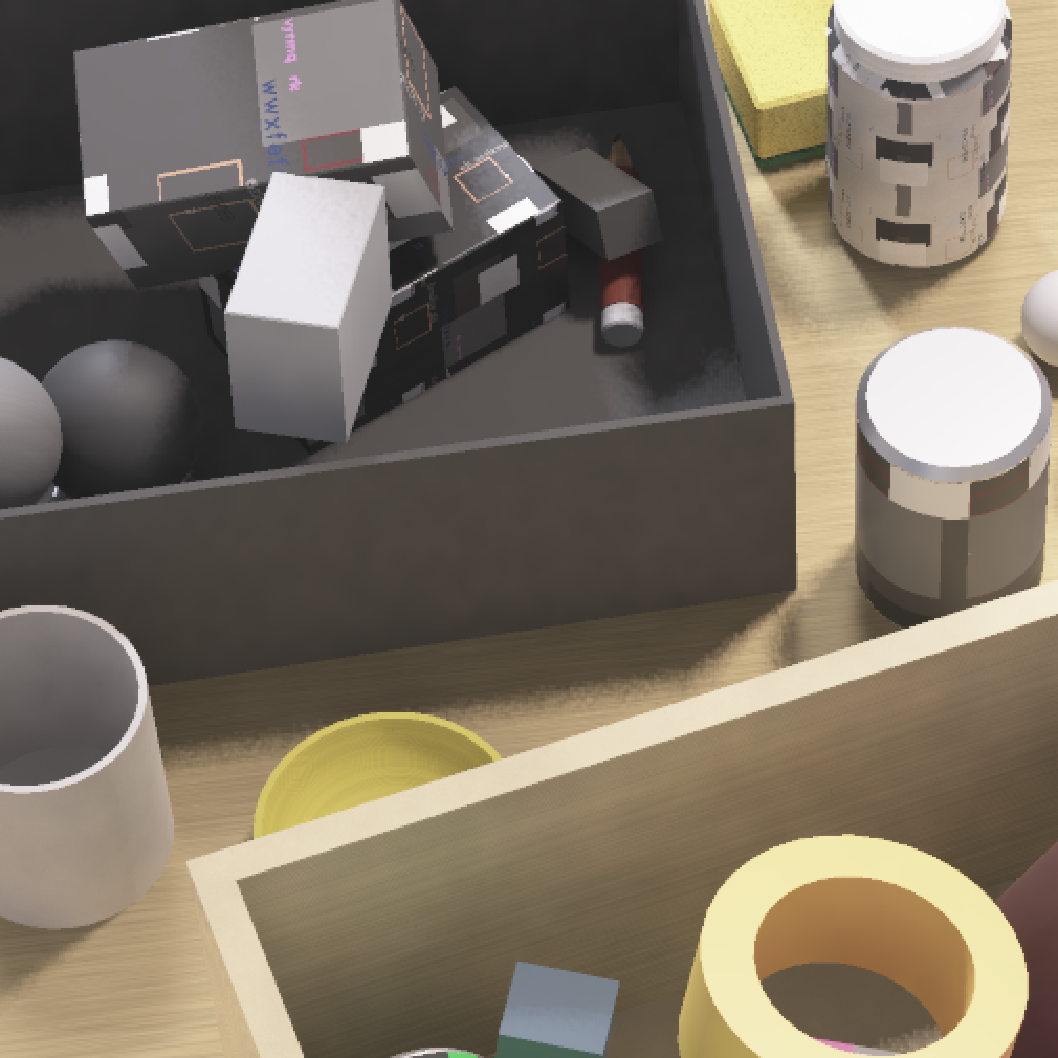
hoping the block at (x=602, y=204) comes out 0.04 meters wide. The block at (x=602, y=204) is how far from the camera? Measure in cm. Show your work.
True size ≈ 3.5 cm
Endpoints: (564, 220), (639, 182)
Size in the image = √((639 - 564)² + (220 - 182)²) = 84 px
Focal length ≈ 5170 px
Depth = focal length × true size / size in the image = 5170 × 3.5 / 84 = 215.4 cm
